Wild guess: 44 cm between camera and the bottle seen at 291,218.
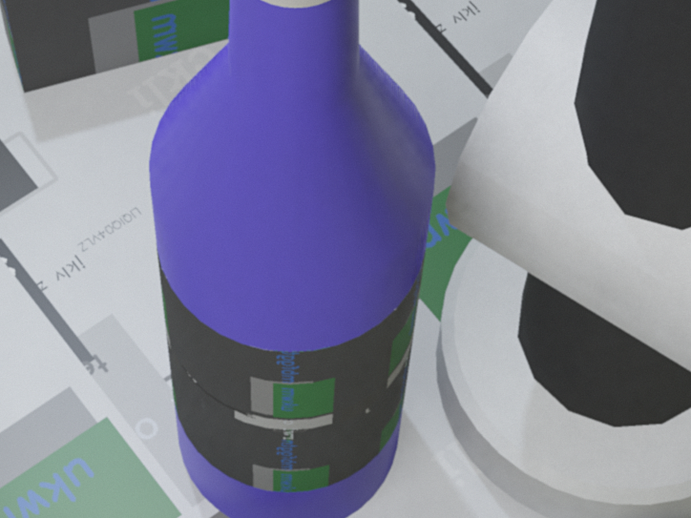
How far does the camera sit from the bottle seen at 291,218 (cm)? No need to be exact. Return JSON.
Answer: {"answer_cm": 52}
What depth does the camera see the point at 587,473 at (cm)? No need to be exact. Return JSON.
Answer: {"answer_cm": 68}
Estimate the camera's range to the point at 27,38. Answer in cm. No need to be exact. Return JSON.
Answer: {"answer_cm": 75}
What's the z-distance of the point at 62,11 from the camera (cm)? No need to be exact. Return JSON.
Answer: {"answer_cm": 74}
